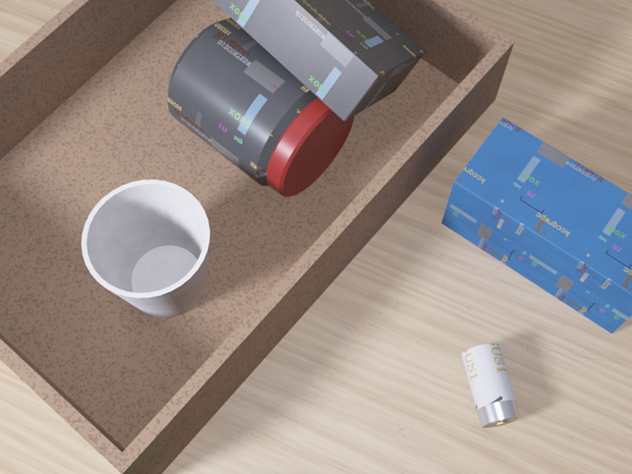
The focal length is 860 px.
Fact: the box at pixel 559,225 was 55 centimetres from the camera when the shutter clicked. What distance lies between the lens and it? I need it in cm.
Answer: The camera is 55 centimetres from the box at pixel 559,225.
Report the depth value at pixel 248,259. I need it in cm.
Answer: The camera is 61.5 centimetres from pixel 248,259.
